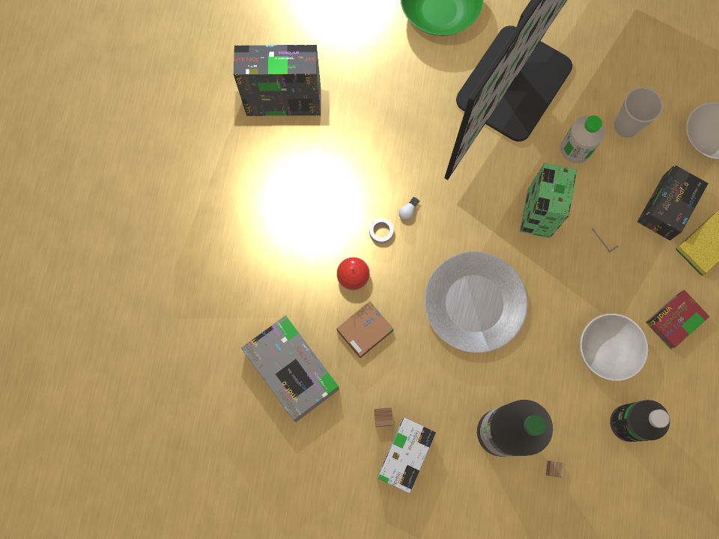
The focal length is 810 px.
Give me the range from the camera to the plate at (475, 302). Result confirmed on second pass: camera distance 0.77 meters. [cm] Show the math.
Depth ≈ 77.0 cm, as given
So the depth is 77.0 cm.
